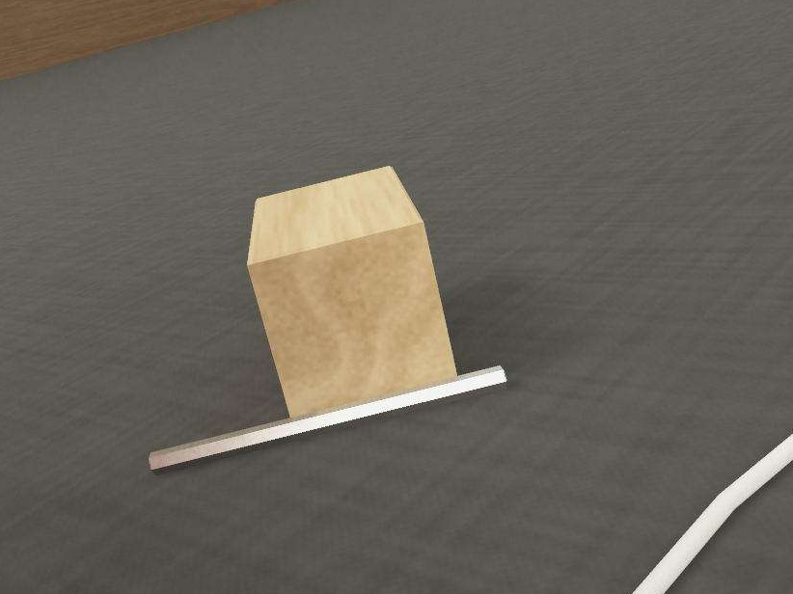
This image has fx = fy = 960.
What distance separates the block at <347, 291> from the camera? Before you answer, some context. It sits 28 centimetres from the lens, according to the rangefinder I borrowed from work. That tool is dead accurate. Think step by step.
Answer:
Distance from the camera: about 28.0 cm, as given
There's nothing to calculate: the depth is 28.0 cm.
